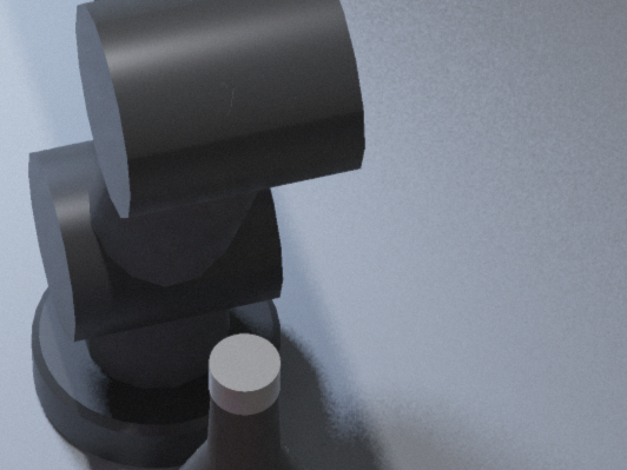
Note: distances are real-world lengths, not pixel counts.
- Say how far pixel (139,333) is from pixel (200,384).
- 0.05 m
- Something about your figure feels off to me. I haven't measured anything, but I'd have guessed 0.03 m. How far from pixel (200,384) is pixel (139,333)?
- 0.05 m
